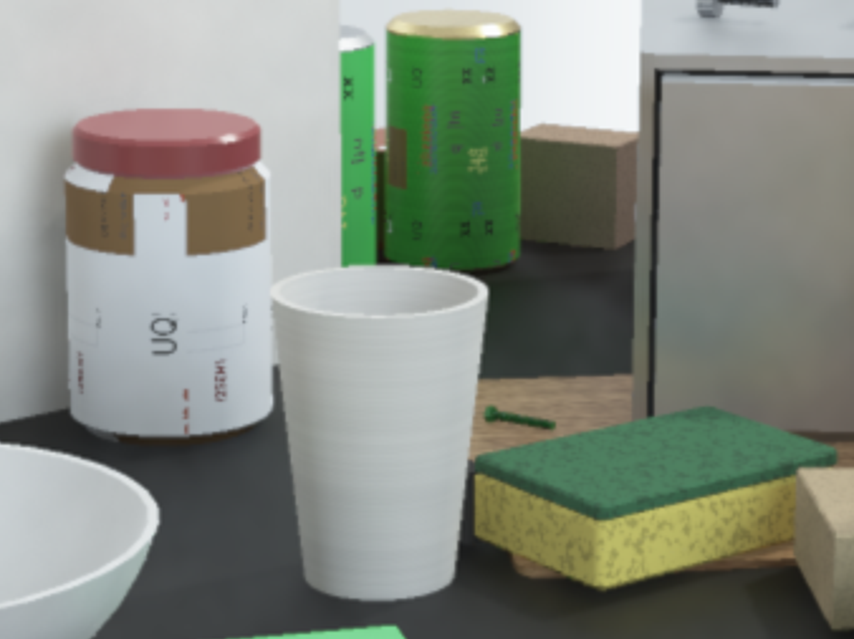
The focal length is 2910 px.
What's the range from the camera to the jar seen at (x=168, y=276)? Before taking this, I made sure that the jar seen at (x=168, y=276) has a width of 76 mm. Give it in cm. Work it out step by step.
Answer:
True span = 7.6 cm (as stated)
Edges: (69, 279), (269, 275)
Span in pixels = √((269 - 69)² + (279 - 275)²) = 200 px
Depth = focal length · true span / span in pixels = 2910 · 7.6 / 200 = 110.6 cm
